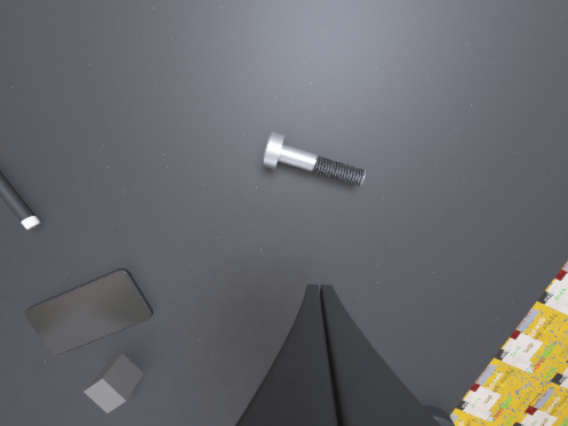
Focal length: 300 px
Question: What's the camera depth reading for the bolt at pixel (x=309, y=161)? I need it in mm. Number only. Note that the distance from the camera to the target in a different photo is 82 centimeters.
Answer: 313

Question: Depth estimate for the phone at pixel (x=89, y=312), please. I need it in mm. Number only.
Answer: 390

